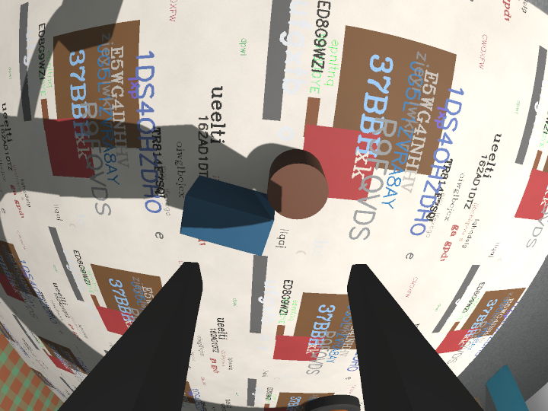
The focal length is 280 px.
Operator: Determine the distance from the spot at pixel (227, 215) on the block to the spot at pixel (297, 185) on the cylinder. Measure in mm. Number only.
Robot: 46
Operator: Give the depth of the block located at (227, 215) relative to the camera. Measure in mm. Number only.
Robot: 174
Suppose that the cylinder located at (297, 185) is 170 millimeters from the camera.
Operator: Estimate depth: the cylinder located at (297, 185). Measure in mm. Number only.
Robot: 170
